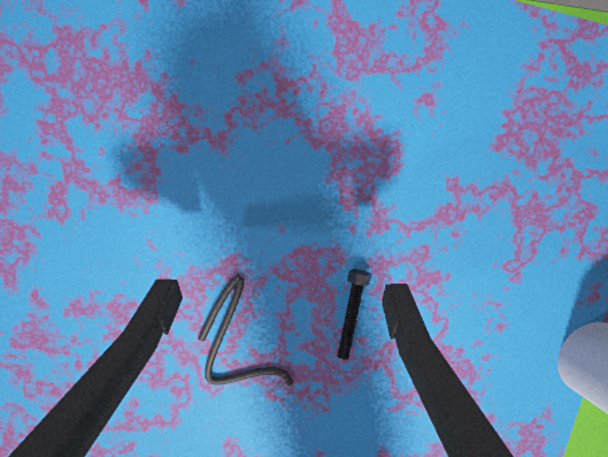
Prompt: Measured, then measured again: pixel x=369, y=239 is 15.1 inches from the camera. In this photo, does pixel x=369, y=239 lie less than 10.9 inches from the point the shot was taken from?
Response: nope

